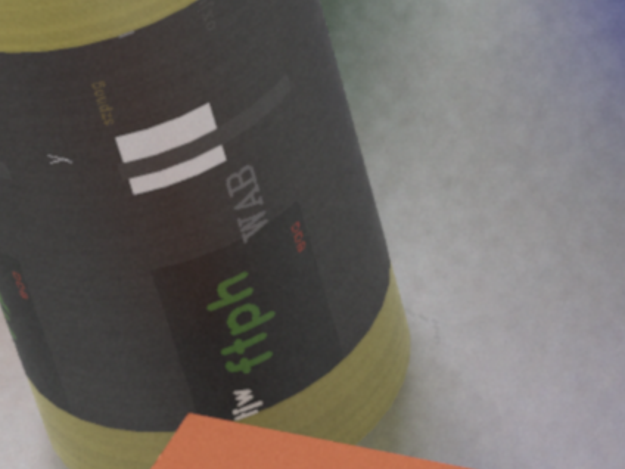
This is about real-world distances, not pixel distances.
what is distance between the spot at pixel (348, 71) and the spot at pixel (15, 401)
8.4 centimeters

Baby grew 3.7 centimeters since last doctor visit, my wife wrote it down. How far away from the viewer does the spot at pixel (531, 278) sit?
58.9 centimeters

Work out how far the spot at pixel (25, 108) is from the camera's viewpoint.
52.2 centimeters

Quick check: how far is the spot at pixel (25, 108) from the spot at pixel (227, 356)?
5 centimeters

